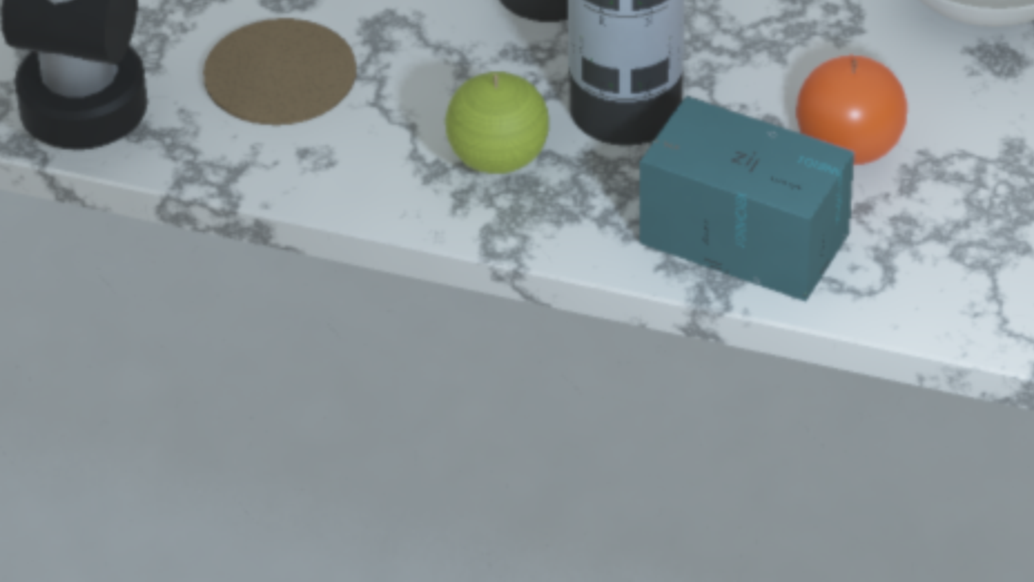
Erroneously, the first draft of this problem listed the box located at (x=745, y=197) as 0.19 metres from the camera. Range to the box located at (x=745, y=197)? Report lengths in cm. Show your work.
Physical span ≈ 14.2 cm
Endpoints: (641, 160), (847, 233)
Span in pixels = sqrt((847 - 641)^2 + (233 - 160)^2) = 219 px
Focal length ≈ 3700 px
Depth = focal length * physical span / span in pixels = 3700 * 14.2 / 219 = 239.9 cm
